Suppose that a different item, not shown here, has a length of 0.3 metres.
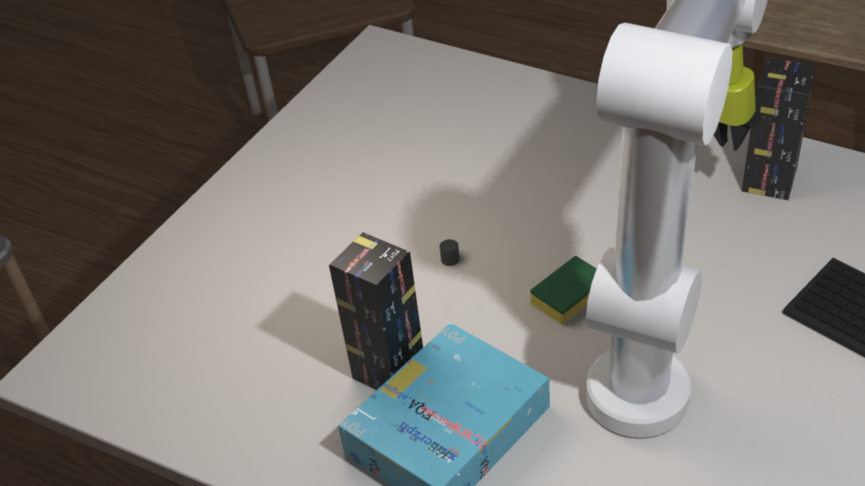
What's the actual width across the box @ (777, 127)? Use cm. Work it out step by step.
Distance ≈ 163.9 cm
Endpoints: (755, 124), (803, 133)
Apparent size = √((803 - 755)² + (133 - 124)²) = 49 px
Focal length ≈ 1140 px
Physical size = distance · apparent size / focal length = 163.9 · 49 / 1140 = 7.0 cm
